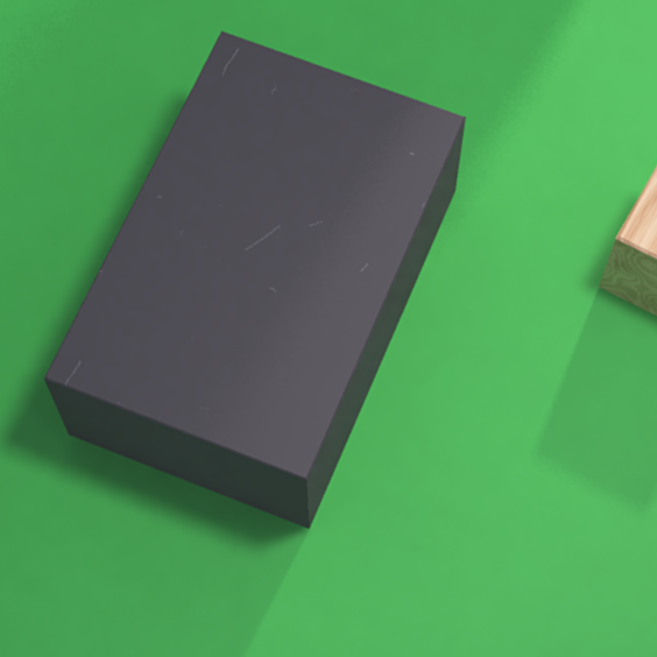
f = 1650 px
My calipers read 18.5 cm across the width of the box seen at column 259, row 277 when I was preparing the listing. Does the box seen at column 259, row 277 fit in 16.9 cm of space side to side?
No.
